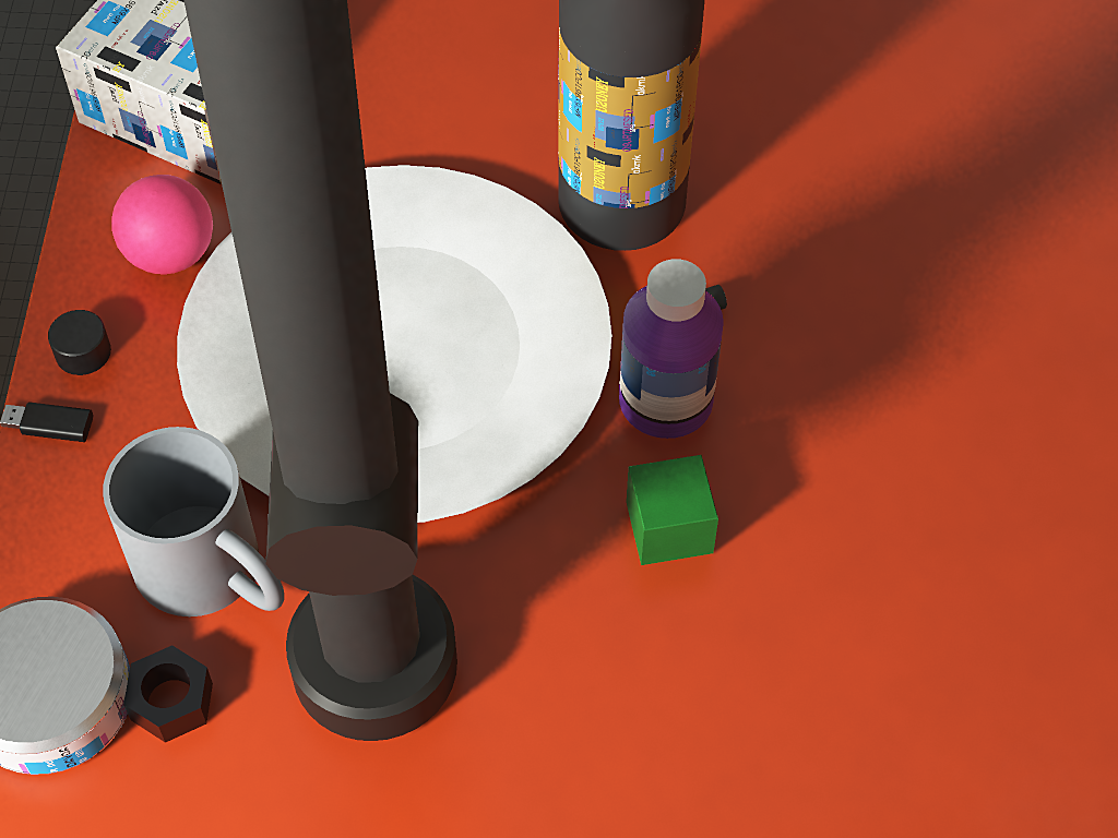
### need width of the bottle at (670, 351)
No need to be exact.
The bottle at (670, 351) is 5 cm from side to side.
In reality, the bottle at (670, 351) is 5 cm wide.

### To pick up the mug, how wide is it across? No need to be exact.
Edge to edge, the mug spans 6 cm.

